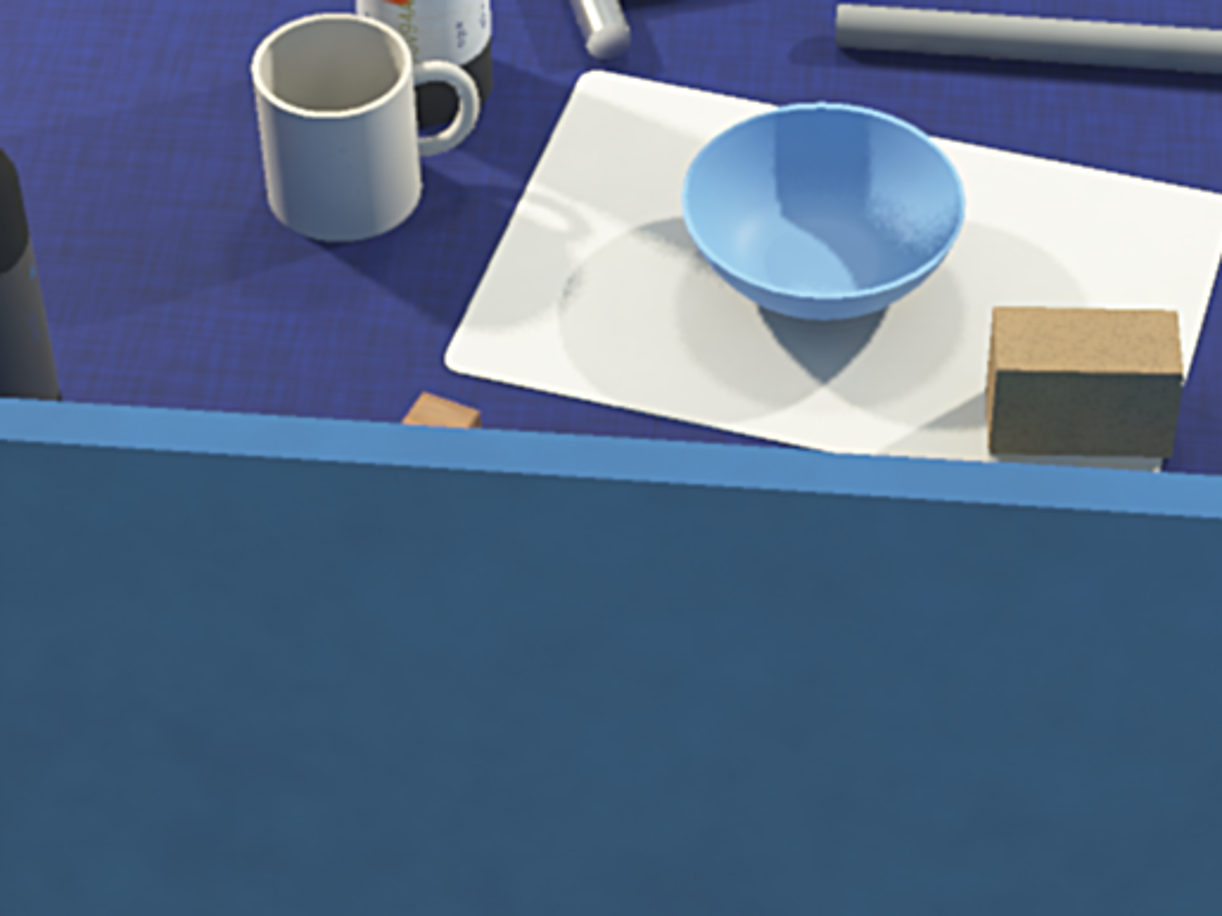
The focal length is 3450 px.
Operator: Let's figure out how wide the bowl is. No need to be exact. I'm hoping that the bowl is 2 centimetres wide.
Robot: Close to 16 centimetres.
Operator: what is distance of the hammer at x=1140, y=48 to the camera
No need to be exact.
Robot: 204 centimetres.
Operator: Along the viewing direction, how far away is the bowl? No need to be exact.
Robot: It's roughly 197 centimetres from the lens.
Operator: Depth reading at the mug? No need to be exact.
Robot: It's roughly 191 centimetres from the lens.
